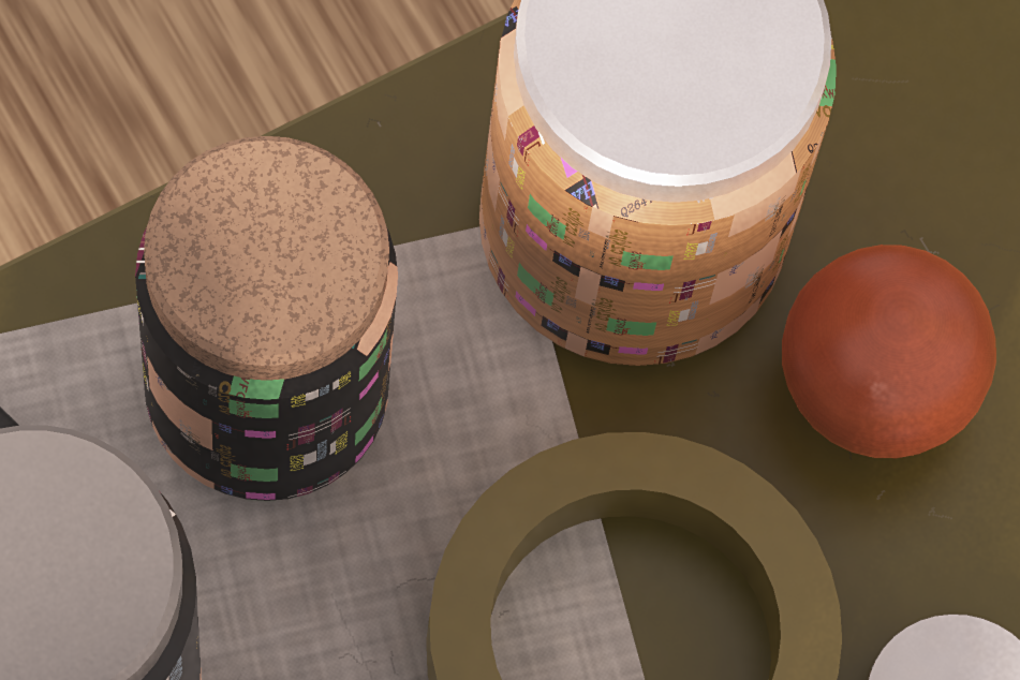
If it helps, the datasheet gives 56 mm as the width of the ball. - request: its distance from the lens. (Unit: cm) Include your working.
True size = 5.6 cm (from the question)
Edges: (782, 351), (995, 351)
Size in pixels = 995 - 782 = 213 px
Focal length ≈ 4430 px
Depth = focal length × true size / size in pixels = 4430 × 5.6 / 213 = 116.5 cm
